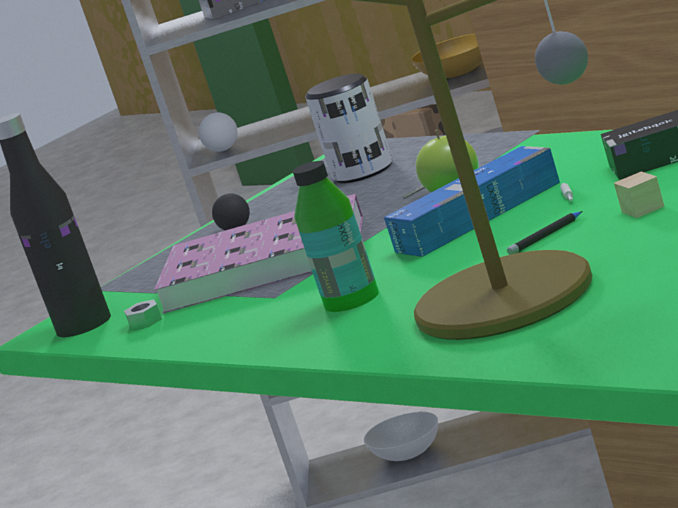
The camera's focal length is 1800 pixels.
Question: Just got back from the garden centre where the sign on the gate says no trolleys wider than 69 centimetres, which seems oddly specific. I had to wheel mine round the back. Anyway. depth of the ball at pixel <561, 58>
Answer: Estimated at 144 centimetres.

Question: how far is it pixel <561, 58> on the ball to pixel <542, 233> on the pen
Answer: That's roughly 27 centimetres.

